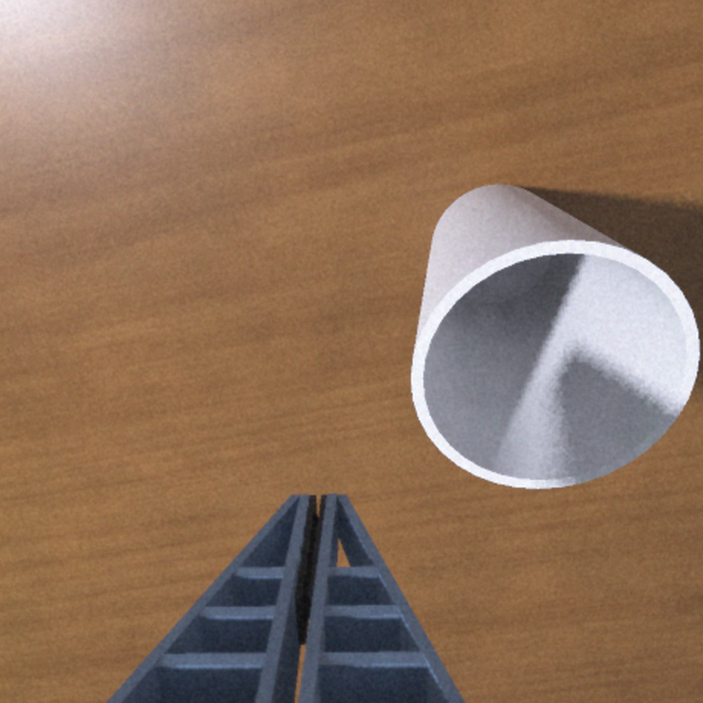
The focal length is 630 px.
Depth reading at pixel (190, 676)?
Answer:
Approximately 7.7 centimeters
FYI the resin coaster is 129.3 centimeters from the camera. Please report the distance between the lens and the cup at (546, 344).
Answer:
Approximately 21.8 centimeters
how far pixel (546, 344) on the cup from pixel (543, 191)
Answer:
Approximately 6 centimeters
